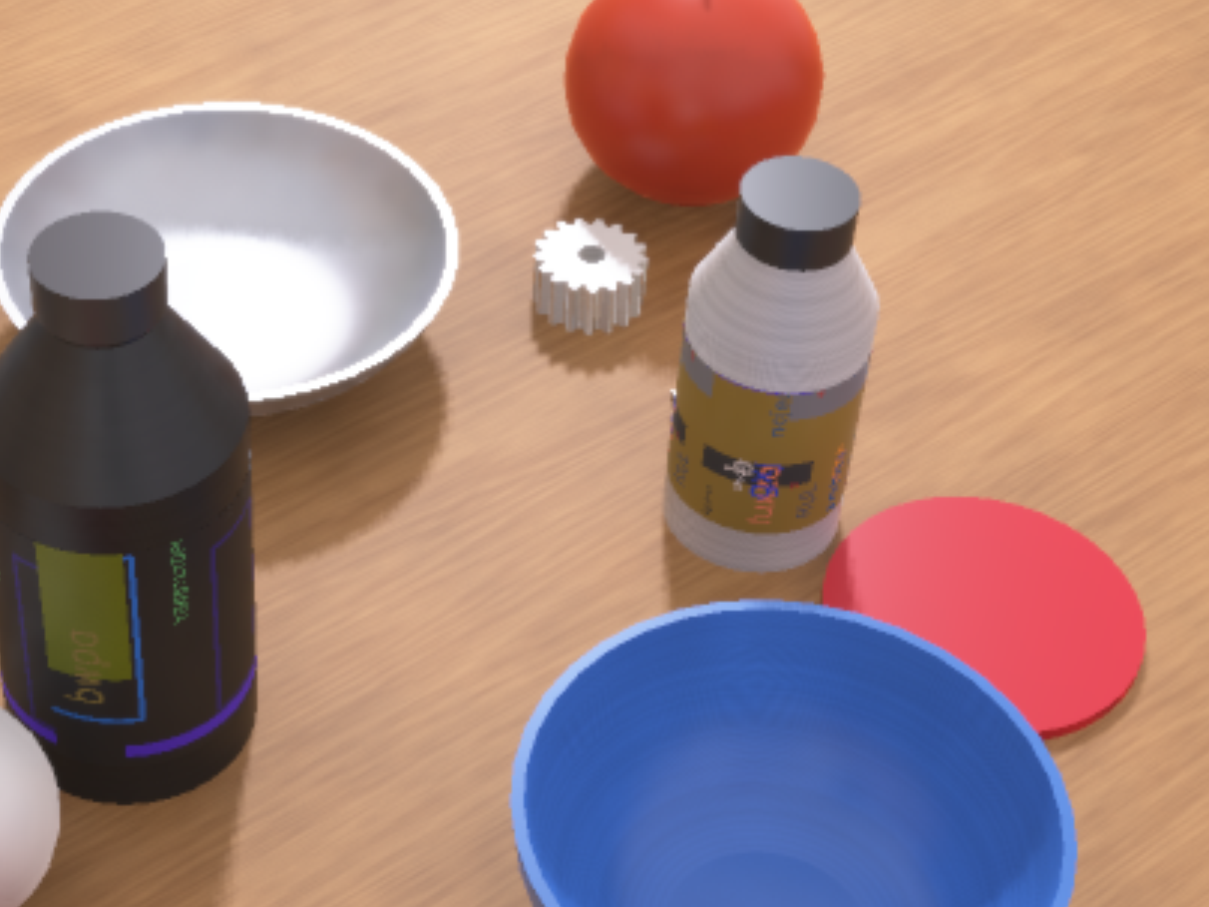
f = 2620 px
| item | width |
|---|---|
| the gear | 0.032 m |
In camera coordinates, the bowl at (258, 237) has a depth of 0.759 m.
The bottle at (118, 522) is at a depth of 0.549 m.
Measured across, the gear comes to 0.032 m.
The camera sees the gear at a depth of 0.732 m.
